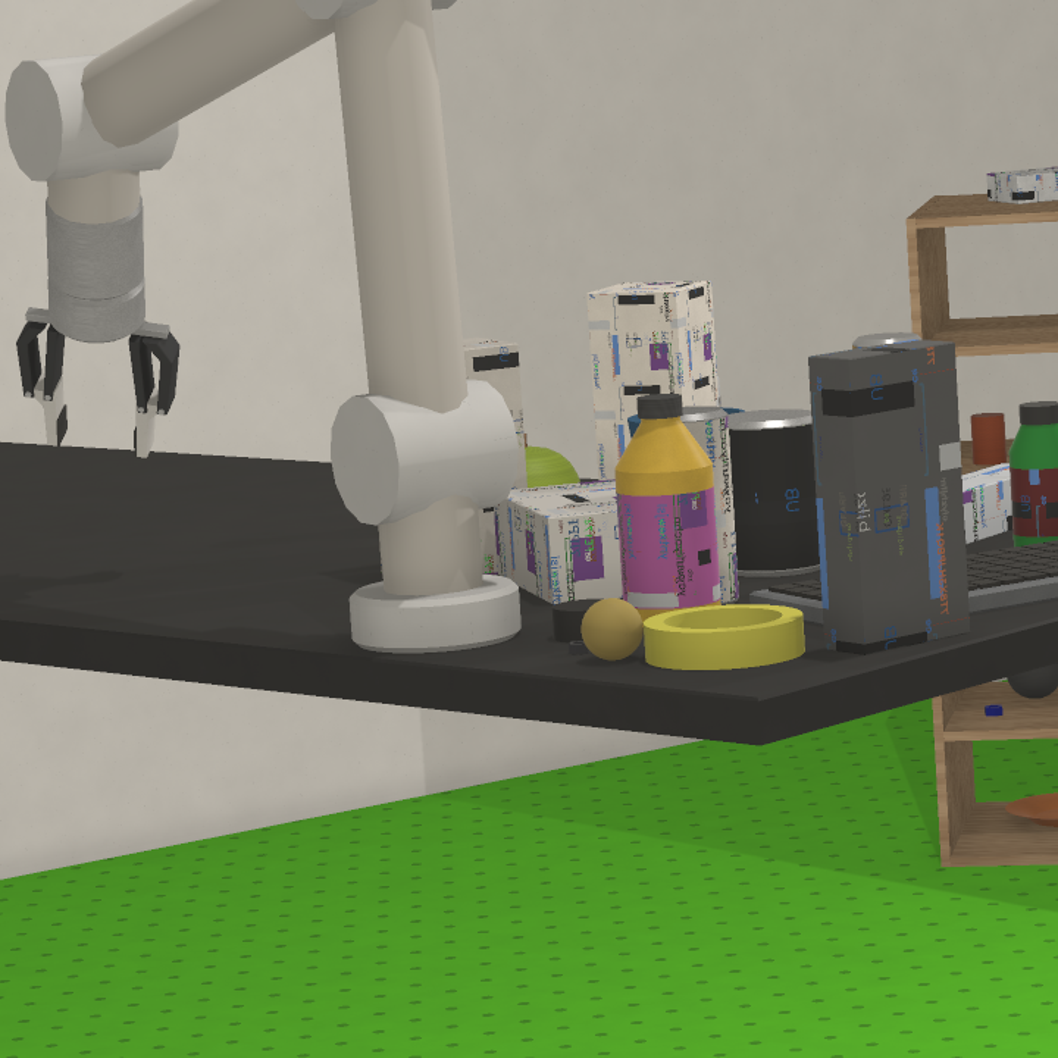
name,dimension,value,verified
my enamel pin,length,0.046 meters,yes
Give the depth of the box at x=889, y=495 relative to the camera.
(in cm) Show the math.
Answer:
Real size ≈ 19.2 cm
Edge pixels: (881, 346), (898, 647)
Apparent size = √((898 − 881)² + (647 − 346)²) = 301 px
Focal length ≈ 4710 px
Distance from the camera = focal length × real size ÷ apparent size = 4710 × 19.2 ÷ 301 = 300.4 cm
